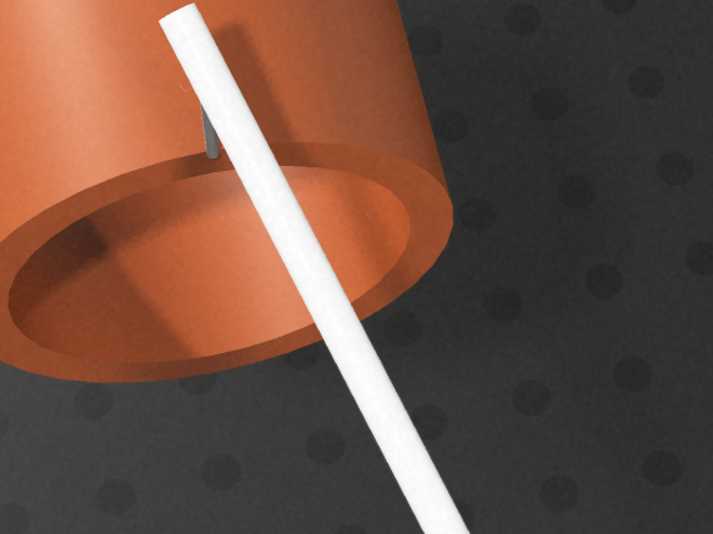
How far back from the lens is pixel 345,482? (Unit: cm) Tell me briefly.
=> Close to 94 centimeters.
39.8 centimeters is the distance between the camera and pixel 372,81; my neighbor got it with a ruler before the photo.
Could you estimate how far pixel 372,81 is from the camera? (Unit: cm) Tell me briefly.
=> The camera is 39.8 centimeters from pixel 372,81.
